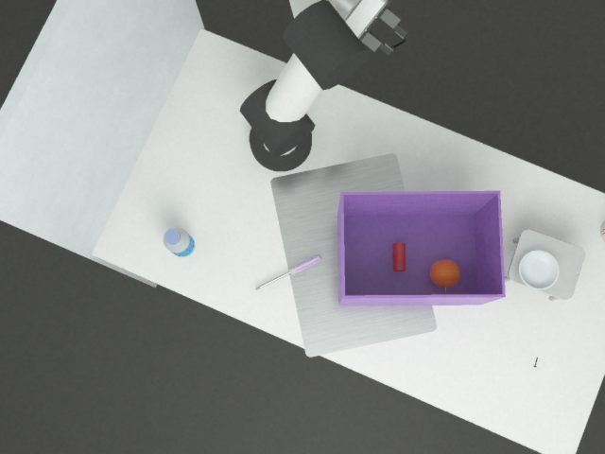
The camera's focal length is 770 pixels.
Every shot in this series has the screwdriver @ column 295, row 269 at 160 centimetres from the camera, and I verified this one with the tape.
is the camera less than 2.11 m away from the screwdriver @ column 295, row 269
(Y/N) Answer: Y
